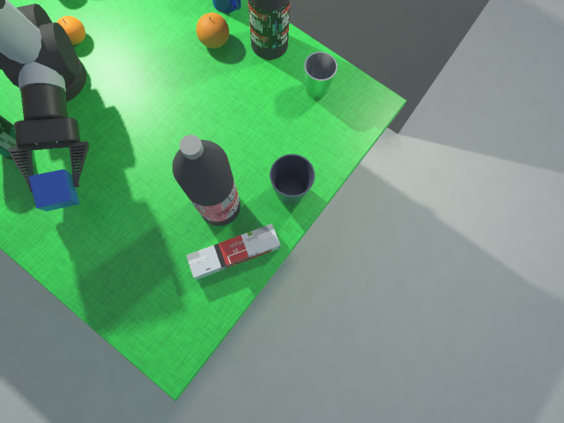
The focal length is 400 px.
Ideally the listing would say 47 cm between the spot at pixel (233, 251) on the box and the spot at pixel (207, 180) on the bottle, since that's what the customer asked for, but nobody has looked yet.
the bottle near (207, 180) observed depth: 59.5 cm
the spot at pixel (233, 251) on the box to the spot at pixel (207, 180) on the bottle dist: 22.7 cm
